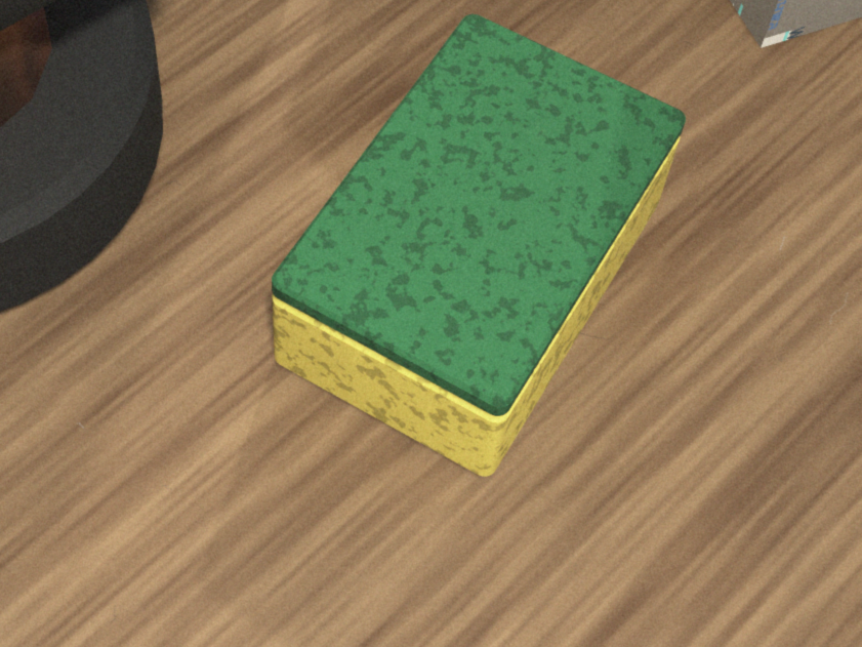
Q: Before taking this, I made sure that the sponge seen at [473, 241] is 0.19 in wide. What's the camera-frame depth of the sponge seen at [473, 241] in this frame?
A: 13.9 in.
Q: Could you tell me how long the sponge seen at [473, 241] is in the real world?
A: 3.7 in.
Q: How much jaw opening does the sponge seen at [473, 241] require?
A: About 2.5 in, going by the photo. Is 0.19 in a typo?
